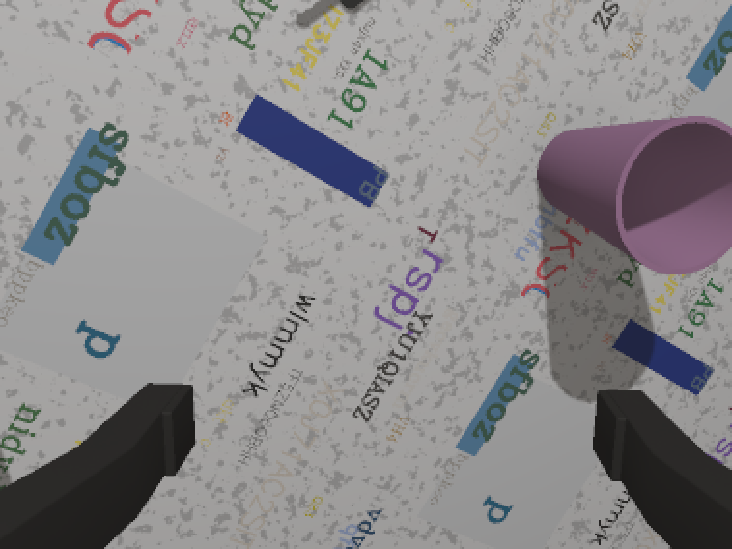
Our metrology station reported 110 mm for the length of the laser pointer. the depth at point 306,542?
Looks like 426 mm.
